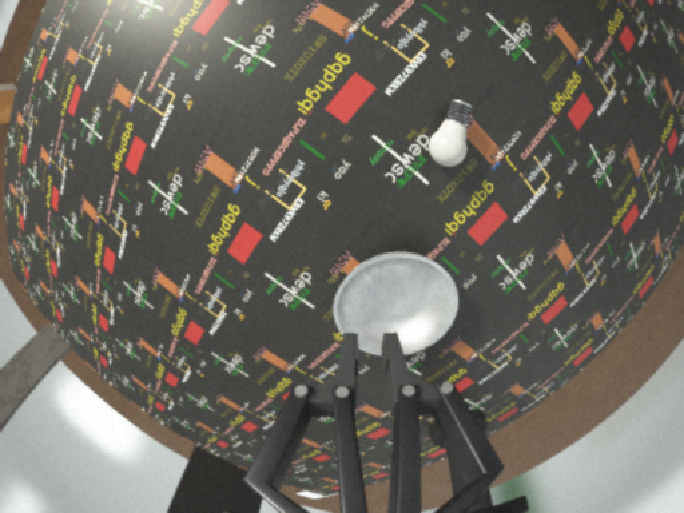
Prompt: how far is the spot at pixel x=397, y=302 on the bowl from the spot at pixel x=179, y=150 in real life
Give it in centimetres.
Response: 24 centimetres

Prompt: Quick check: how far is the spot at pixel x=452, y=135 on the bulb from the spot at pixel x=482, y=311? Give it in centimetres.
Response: 17.3 centimetres

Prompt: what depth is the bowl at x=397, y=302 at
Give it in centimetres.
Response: 23.7 centimetres

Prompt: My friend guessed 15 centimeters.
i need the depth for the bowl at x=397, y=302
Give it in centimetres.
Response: 23.7 centimetres

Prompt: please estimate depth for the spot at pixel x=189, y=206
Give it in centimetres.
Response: 21.6 centimetres

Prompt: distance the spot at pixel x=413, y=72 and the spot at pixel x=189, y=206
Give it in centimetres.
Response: 21.9 centimetres

